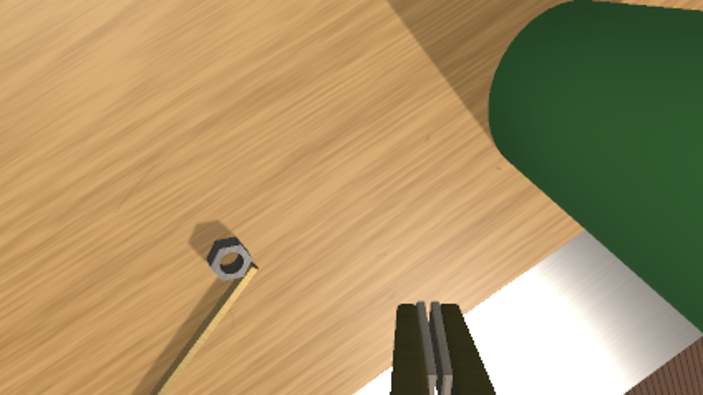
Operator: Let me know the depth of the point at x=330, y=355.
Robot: Somewhere near 21.6 centimetres.
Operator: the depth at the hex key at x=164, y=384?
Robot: Maybe 19.2 centimetres.
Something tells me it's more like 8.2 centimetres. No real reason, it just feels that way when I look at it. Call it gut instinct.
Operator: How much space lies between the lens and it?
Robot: 19.2 centimetres, roughly.
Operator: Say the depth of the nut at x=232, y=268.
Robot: Depth: 18.7 centimetres.
